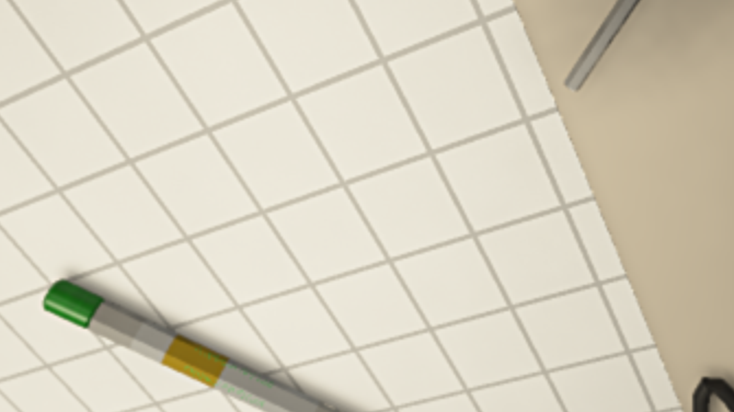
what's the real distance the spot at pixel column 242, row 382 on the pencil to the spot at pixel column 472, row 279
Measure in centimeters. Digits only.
8.3
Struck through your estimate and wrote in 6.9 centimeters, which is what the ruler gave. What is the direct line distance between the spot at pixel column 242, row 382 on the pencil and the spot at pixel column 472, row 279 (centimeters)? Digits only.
6.9
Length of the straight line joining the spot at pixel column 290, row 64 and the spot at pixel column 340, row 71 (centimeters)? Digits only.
1
